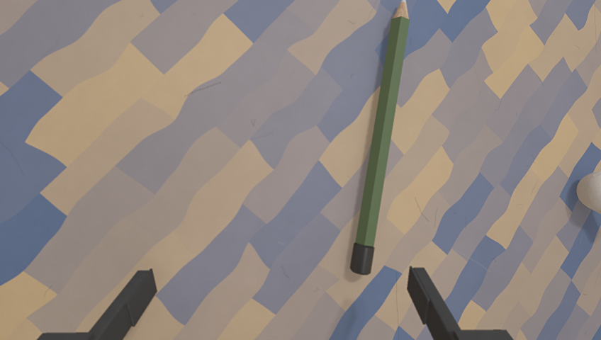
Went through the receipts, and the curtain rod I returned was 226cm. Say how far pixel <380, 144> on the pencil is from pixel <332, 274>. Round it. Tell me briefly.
Approximately 7cm.

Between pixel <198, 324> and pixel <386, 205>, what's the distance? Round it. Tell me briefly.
Roughly 10cm in a straight line.

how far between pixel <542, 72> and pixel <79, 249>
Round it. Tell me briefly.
Around 26cm.

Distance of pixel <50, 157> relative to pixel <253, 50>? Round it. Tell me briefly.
approx 9cm

